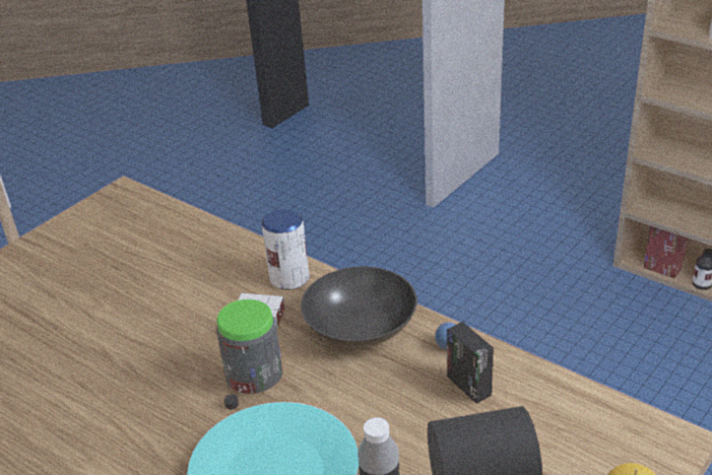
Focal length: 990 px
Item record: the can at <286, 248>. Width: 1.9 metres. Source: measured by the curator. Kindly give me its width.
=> I think there's been a mix-up: it looks like 0.06 metres, not 1.9 metres.
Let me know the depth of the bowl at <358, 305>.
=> 1.59 metres
